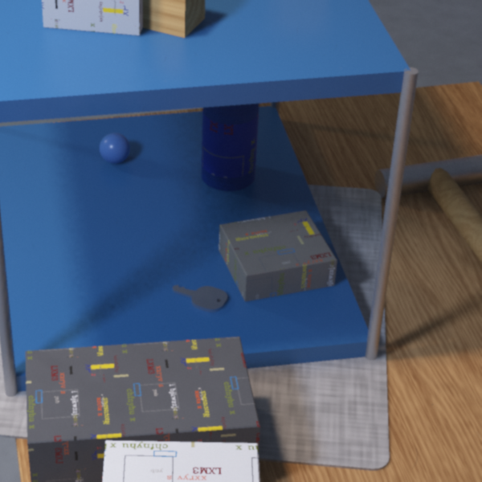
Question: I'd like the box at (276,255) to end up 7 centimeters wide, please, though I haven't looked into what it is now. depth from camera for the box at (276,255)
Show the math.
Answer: Actual size ≈ 8.6 cm
Endpoints: (227, 264), (328, 246)
Size in the image = √((328 − 227)² + (264 − 246)²) = 103 px
Focal length ≈ 1250 px
Distance from the camera = focal length × actual size ÷ size in the image = 1250 × 8.6 ÷ 103 = 104.4 cm
